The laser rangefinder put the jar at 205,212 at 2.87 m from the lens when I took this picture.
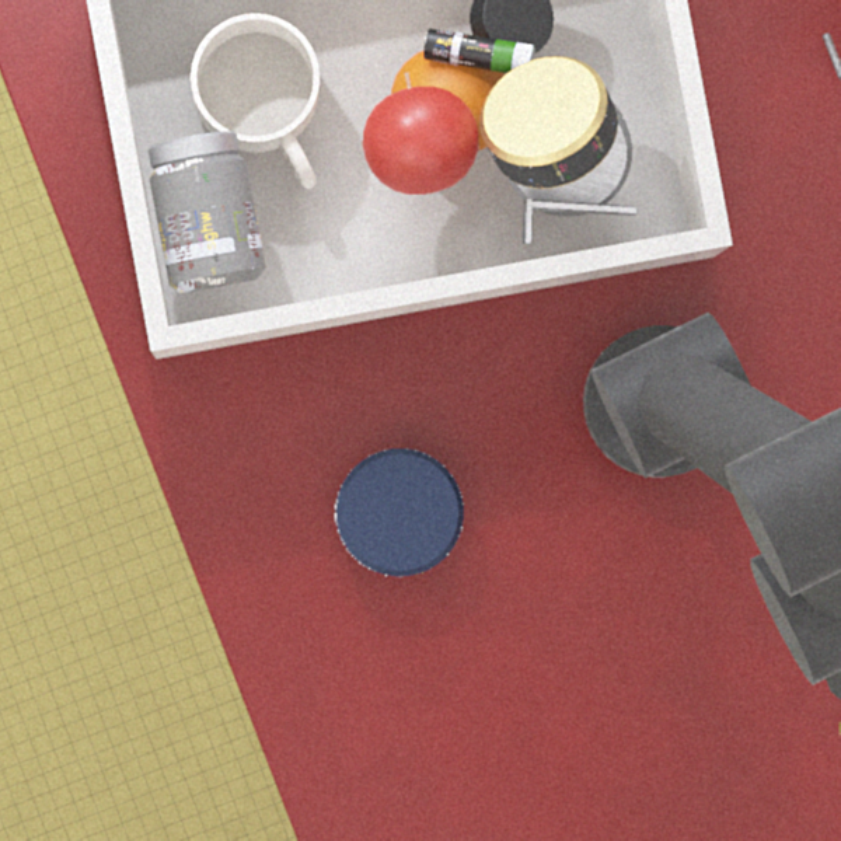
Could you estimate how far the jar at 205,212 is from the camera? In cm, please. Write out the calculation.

Depth ≈ 287.0 cm (given)
So the depth is 287.0 cm.
